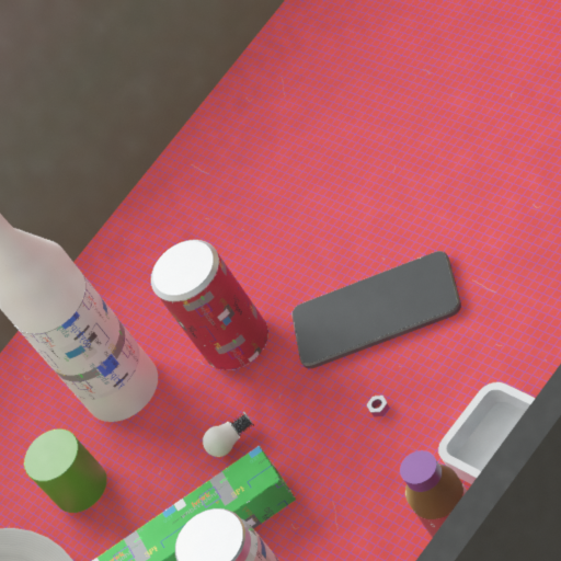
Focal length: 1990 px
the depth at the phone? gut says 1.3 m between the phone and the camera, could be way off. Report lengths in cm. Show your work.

Physical size ≈ 15.3 cm
Edges: (296, 339), (454, 280)
Size in the image = √((454 − 296)² + (339 − 280)²) = 169 px
Distance from the camera = focal length × physical size / size in the image = 1990 × 15.3 / 169 = 180.2 cm
